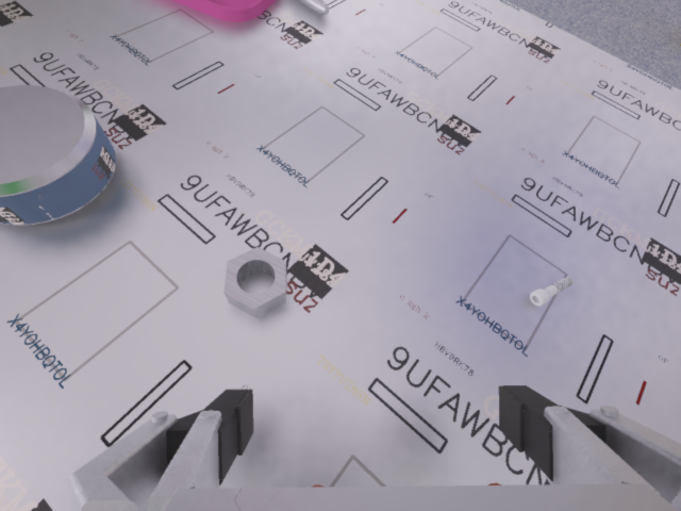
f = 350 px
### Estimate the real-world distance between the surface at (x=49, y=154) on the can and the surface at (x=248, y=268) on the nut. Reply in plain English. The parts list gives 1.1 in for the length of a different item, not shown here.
Looks like 4.9 in.

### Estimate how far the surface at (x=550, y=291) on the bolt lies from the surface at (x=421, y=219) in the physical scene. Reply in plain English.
3.6 in

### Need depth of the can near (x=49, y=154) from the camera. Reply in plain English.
The can near (x=49, y=154) sits about 7.6 in away.

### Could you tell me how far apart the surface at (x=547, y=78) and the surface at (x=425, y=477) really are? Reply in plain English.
14.2 in or so.

